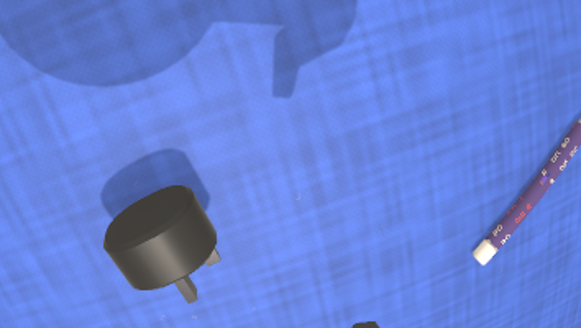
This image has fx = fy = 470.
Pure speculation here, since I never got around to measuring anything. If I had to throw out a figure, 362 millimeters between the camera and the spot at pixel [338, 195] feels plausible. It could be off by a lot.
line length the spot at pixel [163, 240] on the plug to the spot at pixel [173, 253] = 6 millimeters
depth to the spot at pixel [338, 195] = 204 millimeters
